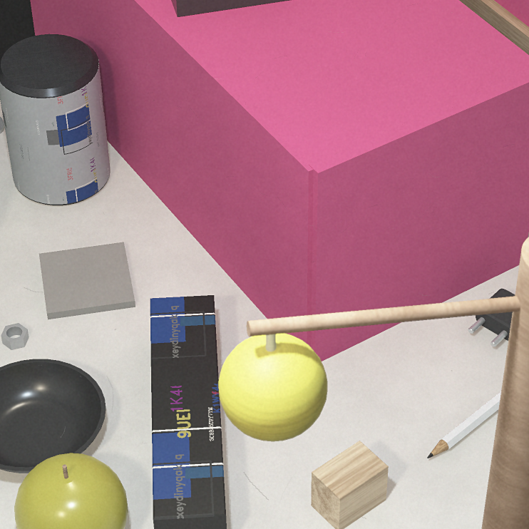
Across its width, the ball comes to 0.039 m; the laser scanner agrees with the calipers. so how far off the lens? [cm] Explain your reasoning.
Actual span ≈ 3.9 cm (your figure)
Edge pixels: (219, 393), (327, 382)
Span in pixels = √((327 − 219)² + (393 − 382)²) = 109 px
Focal length ≈ 1570 px
Depth = focal length × actual span ÷ span in pixels = 1570 × 3.9 ÷ 109 = 56.2 cm
